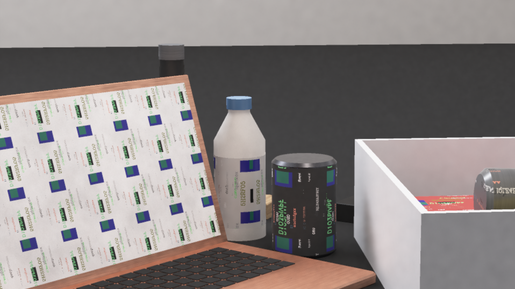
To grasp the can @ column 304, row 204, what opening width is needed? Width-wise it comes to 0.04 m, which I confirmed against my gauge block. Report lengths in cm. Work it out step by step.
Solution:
Physical size ≈ 4.0 cm, as given
No estimate is needed, so the answer is 4.0 cm.
